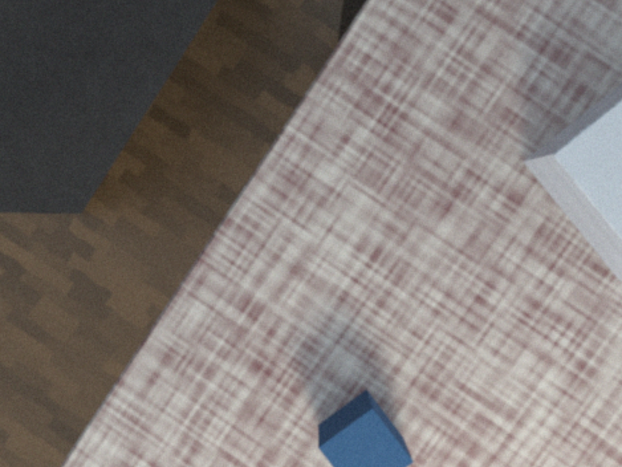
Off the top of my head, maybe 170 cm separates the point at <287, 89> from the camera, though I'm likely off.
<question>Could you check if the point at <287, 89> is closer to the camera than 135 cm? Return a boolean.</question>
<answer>True</answer>
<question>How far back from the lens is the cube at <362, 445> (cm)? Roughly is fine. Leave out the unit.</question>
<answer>34</answer>
